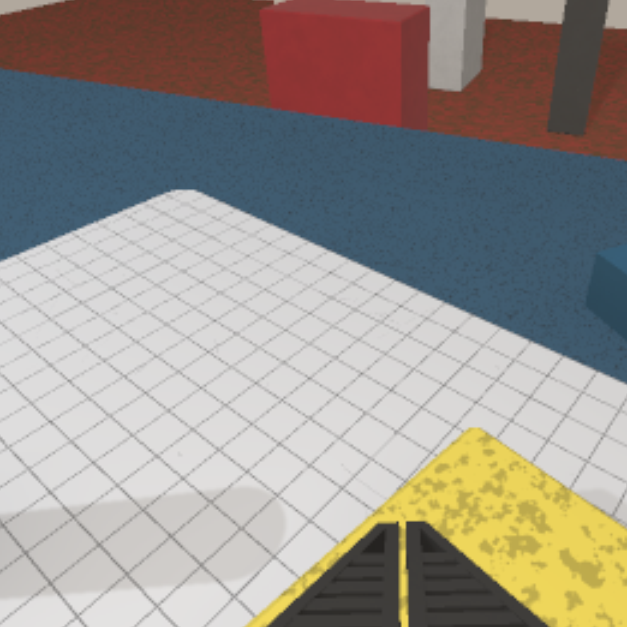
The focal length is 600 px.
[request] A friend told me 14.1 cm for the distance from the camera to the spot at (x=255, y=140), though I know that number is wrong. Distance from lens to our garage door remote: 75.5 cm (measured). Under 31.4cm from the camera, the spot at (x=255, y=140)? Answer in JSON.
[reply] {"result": false}
